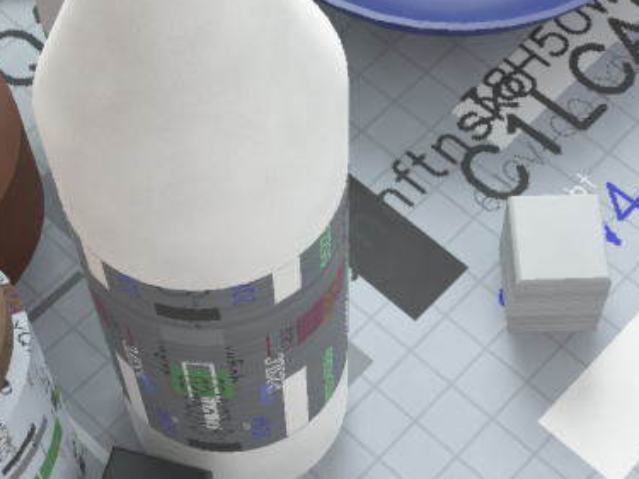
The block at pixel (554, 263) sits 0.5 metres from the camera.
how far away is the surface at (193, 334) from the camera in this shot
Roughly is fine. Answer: ~0.39 metres.
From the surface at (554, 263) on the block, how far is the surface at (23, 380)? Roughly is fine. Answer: ~0.19 metres.
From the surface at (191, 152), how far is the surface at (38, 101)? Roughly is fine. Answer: ~0.05 metres.
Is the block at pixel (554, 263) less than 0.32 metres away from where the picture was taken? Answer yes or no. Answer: No.
